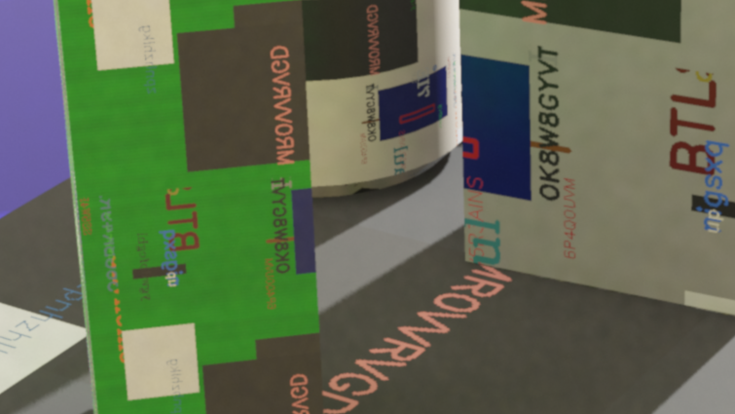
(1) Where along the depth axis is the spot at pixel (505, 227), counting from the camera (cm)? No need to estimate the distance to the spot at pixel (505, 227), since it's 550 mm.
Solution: 55 cm
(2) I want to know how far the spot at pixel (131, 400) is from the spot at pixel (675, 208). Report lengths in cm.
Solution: approximately 15.2 cm
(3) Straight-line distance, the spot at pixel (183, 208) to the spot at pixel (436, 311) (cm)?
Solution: approximately 14.2 cm
